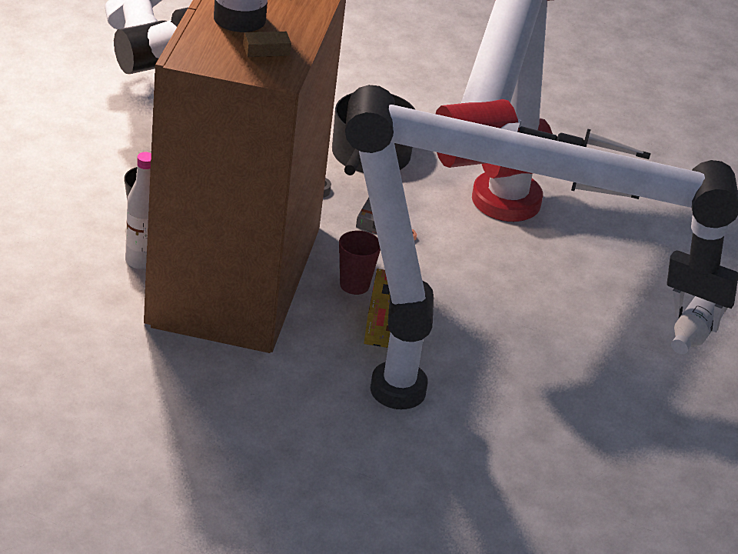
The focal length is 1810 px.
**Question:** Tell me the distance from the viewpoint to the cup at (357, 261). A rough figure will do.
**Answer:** 3.3 meters

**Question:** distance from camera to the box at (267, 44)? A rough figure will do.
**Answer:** 2.9 meters

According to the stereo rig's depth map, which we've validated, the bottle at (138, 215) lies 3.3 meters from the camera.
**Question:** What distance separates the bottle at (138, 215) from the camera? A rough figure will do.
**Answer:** 3.3 meters

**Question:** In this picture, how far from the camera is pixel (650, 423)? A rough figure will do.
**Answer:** 3.2 meters

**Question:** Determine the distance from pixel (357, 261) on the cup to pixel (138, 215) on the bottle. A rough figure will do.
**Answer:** 0.4 meters

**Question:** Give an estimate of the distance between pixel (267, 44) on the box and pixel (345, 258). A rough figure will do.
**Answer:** 0.5 meters

